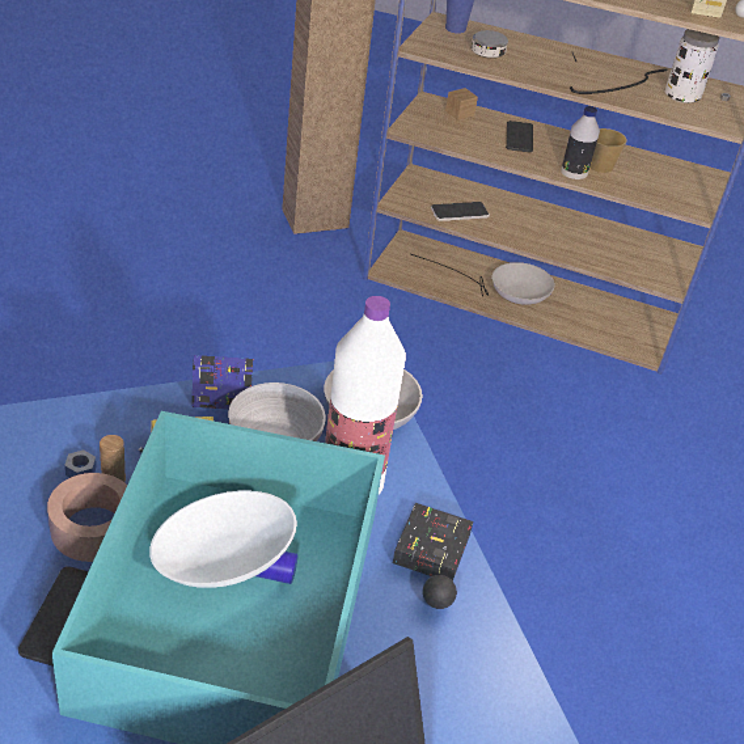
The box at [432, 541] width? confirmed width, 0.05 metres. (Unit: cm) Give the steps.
True size = 5.0 cm (as stated)
Answer: 5.0 cm
